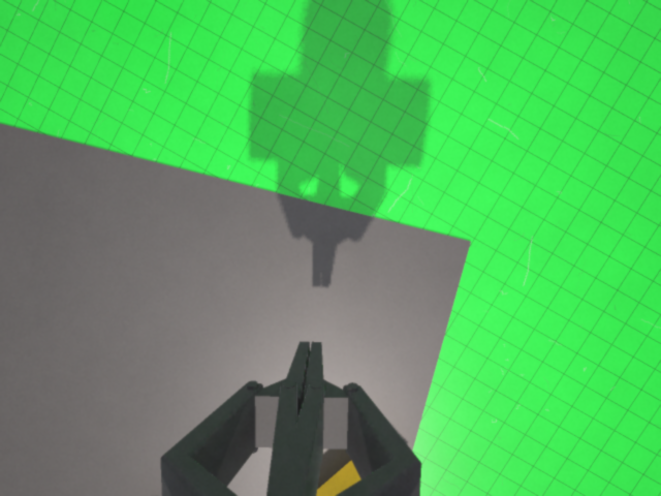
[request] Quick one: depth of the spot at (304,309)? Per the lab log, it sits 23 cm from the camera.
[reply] 23 cm
